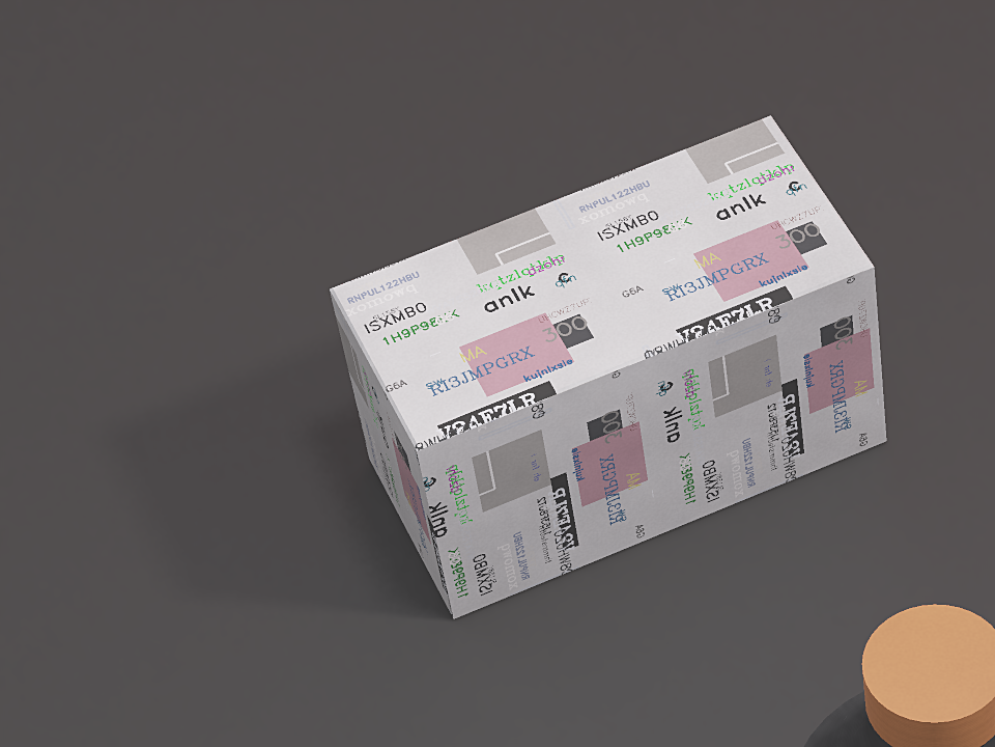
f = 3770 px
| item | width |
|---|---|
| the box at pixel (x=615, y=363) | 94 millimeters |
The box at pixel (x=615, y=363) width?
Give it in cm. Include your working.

Real size = 9.4 cm, as given
So the width is 9.4 cm.
